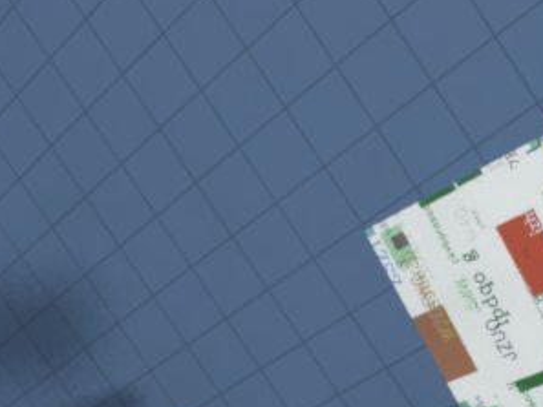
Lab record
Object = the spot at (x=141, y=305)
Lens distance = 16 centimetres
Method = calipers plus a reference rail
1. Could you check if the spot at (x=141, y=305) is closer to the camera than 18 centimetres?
Yes
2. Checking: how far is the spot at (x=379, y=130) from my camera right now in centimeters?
12.6 centimetres
